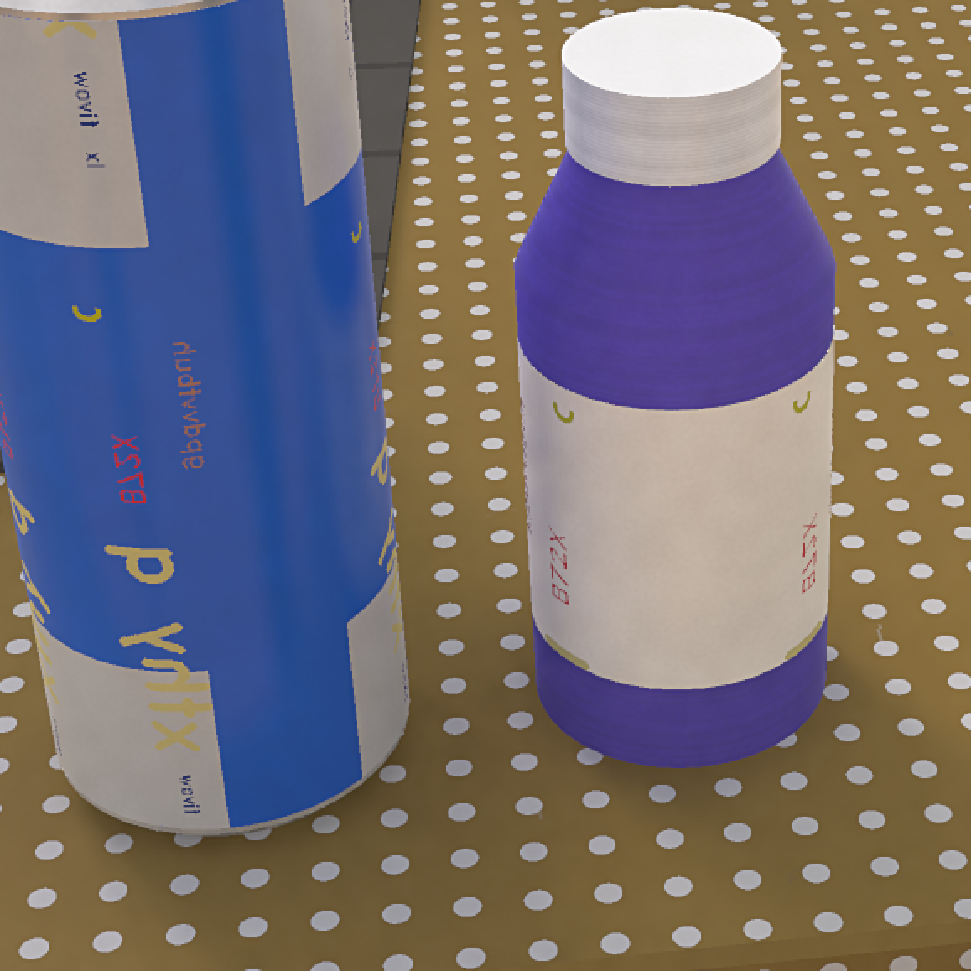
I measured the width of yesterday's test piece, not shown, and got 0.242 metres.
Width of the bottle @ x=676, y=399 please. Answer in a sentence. I'd put it at 0.044 metres.
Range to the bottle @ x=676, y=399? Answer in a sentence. I'd say 0.33 metres.
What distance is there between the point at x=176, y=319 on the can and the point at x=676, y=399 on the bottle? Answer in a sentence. That's roughly 0.069 metres.
